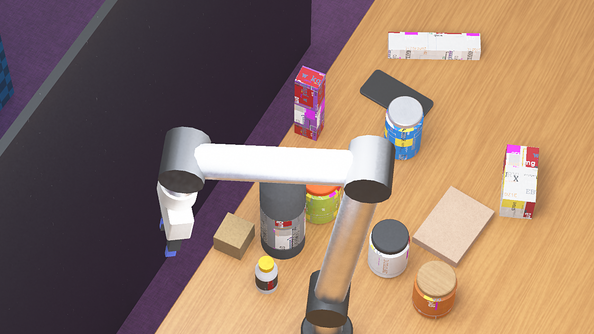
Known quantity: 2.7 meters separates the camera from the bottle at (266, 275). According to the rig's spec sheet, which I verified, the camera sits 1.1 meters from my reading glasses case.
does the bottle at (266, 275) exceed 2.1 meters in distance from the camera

yep

